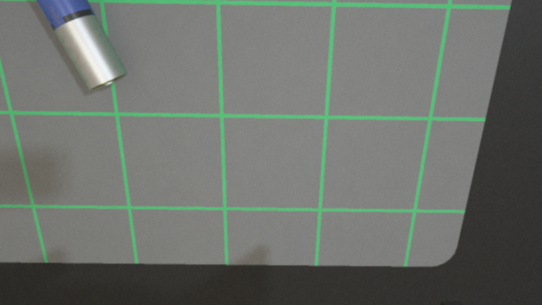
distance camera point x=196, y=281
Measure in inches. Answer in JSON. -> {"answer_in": 9.7}
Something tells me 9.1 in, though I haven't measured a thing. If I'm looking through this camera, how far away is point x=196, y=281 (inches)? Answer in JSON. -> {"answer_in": 9.7}
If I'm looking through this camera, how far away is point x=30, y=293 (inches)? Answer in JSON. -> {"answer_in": 9.8}
